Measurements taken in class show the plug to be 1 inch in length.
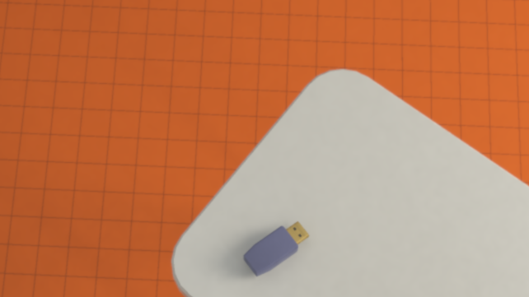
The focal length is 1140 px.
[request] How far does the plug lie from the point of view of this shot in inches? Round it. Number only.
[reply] 17
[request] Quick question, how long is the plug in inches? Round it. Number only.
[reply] 1
